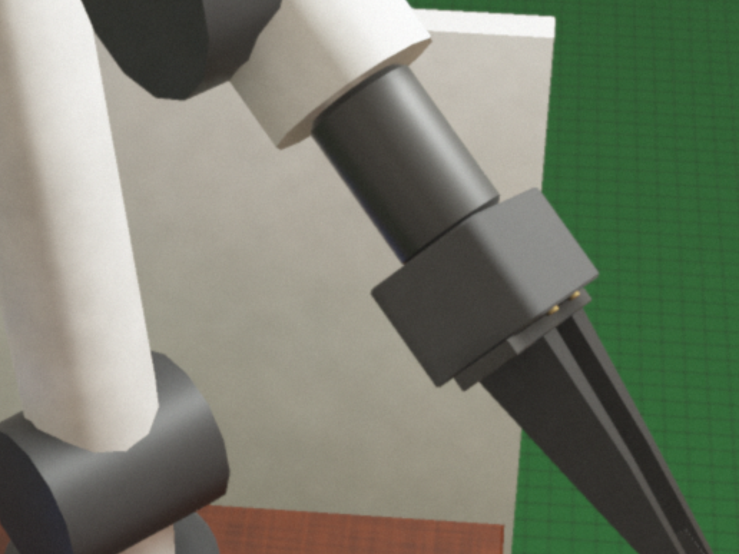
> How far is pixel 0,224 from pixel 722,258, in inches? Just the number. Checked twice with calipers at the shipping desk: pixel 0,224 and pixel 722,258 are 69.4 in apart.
69.4
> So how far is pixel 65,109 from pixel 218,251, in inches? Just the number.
14.7
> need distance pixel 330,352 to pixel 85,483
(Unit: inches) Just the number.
13.7
